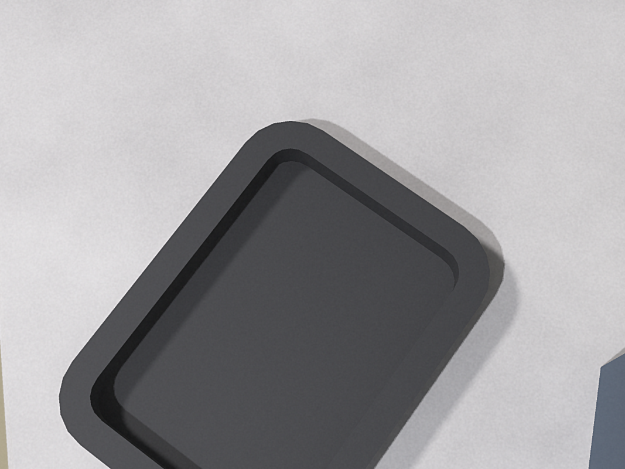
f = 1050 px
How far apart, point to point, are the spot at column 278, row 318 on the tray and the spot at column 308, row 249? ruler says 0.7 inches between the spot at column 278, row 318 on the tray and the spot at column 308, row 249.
I get 0.7 inches.

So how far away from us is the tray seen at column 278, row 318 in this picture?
That's 9.5 inches.

